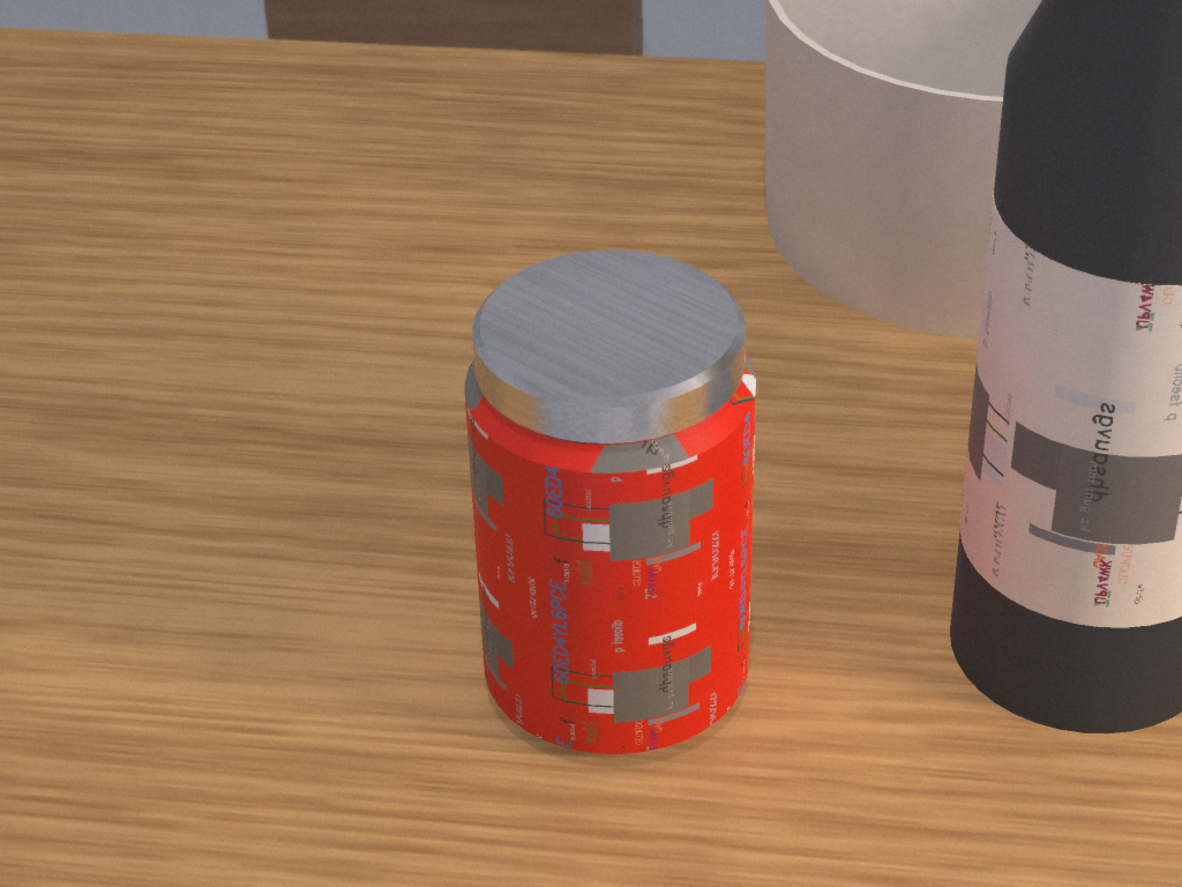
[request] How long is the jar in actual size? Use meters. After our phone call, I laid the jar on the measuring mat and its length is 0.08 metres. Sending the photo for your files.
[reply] 0.08 metres
